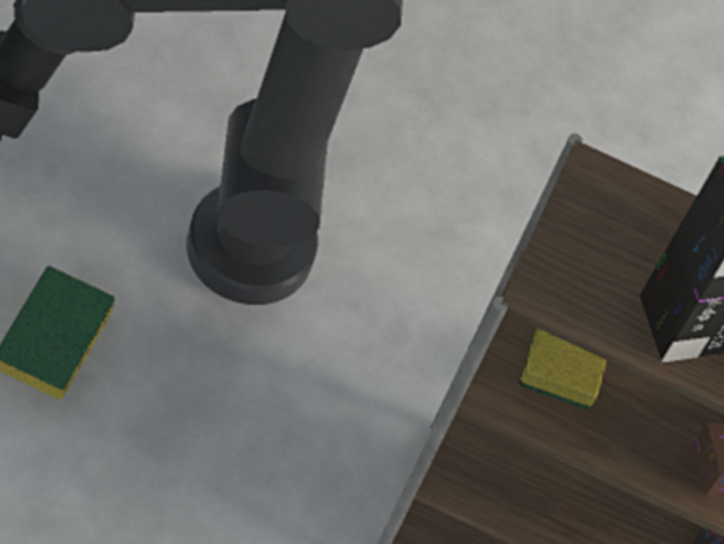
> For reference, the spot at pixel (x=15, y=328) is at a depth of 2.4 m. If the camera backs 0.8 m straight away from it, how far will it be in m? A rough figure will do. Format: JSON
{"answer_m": 3.2}
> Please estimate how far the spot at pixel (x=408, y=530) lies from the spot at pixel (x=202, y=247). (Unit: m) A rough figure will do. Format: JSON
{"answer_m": 0.3}
